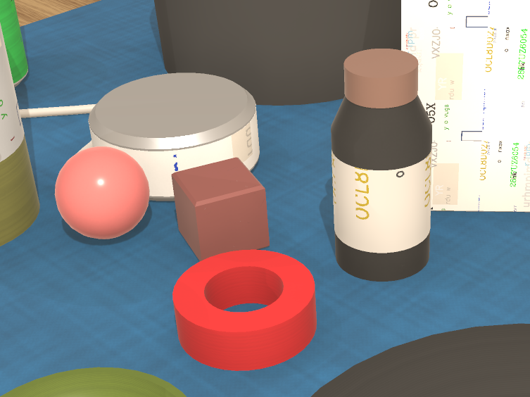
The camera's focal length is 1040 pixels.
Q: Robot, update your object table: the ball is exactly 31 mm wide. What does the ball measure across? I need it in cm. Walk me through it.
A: Actual size ≈ 3.1 cm (given)
There's nothing to calculate: the width is 3.1 cm.
